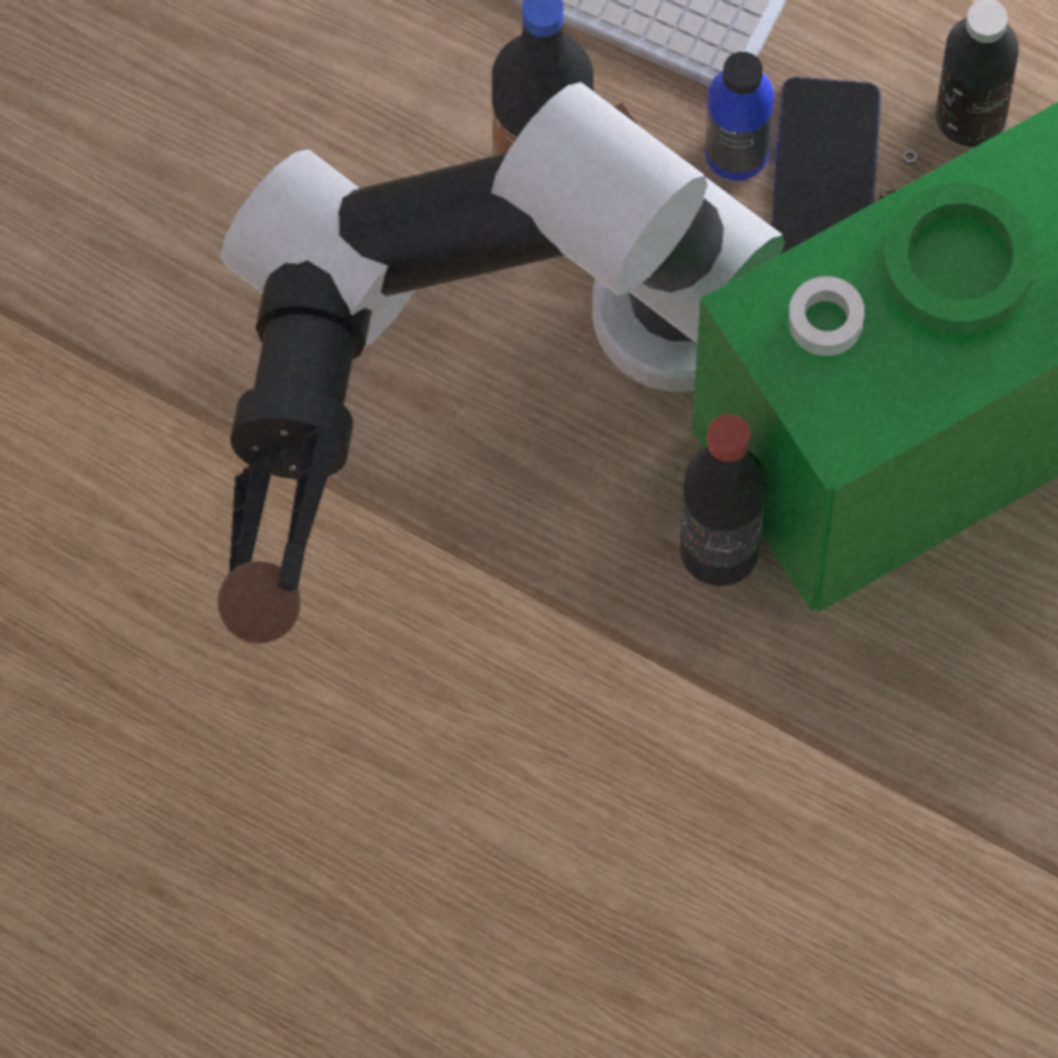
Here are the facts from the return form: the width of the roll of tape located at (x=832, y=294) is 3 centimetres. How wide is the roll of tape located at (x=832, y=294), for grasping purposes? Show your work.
Actual size ≈ 3.0 cm (as stated)
There's nothing to calculate: the width is 3.0 cm.
